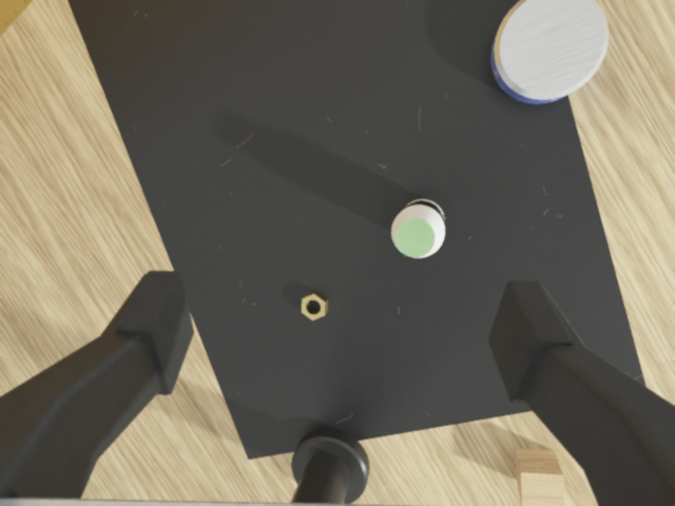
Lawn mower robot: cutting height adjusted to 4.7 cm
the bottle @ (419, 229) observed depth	33.4 cm
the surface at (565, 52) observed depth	34.6 cm
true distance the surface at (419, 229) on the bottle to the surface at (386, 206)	10.9 cm
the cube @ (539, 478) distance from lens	41.9 cm
